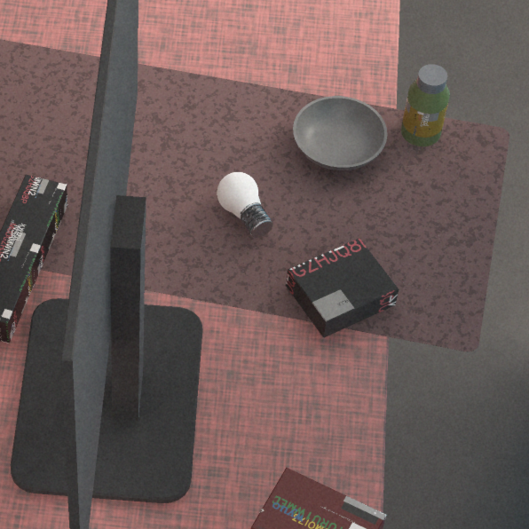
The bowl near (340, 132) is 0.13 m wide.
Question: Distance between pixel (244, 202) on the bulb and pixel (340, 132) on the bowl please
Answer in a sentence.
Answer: The direct distance between pixel (244, 202) on the bulb and pixel (340, 132) on the bowl works out to 0.22 m.

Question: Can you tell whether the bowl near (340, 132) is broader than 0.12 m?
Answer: yes

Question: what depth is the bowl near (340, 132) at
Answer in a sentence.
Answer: The bowl near (340, 132) sits 2.47 m from the camera.

